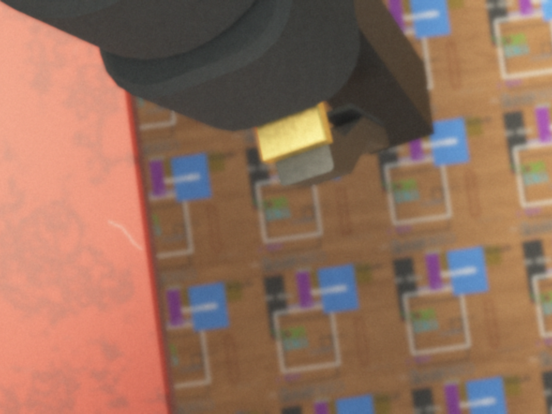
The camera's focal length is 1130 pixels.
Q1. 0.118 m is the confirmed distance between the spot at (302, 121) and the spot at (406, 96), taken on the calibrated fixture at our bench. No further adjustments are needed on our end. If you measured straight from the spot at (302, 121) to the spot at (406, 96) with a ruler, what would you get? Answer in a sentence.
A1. You said it's 0.118 m.

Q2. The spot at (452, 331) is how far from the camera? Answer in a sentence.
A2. It's 1.654 m away.

